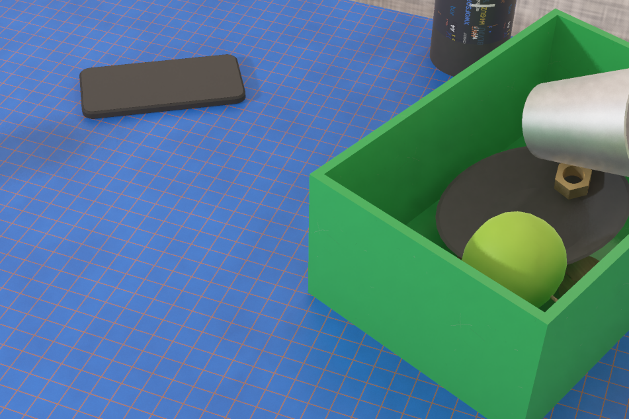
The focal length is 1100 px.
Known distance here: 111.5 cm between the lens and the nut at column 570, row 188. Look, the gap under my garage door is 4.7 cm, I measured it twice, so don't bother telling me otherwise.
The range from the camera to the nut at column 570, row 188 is 111.5 cm.
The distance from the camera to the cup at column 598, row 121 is 103.3 cm.
